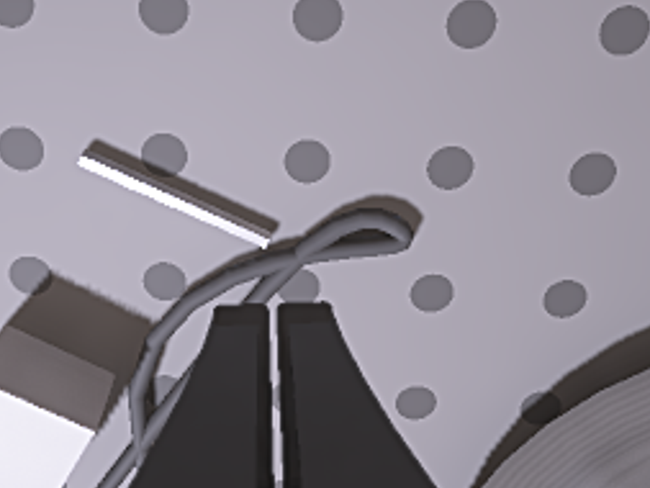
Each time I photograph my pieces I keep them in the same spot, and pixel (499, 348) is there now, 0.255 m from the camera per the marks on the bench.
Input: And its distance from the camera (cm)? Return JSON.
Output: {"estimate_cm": 25.5}
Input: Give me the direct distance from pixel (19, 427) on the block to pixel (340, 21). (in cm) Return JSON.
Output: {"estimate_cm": 16.7}
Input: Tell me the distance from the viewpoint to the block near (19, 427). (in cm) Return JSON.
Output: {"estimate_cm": 21.9}
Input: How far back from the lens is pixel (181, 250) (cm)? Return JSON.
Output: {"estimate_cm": 22.7}
